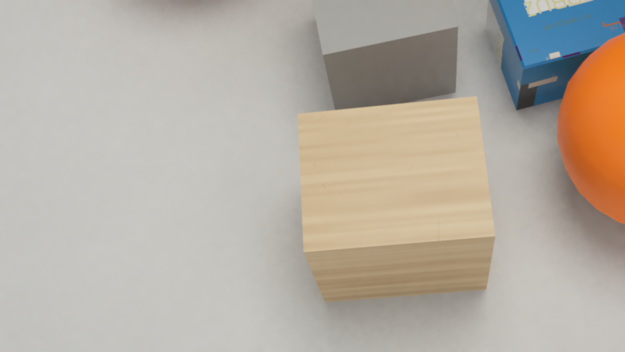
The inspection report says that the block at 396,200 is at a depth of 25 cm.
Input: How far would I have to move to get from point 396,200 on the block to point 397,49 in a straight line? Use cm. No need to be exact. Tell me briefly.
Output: 6 cm
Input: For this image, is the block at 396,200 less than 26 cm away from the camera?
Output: Yes
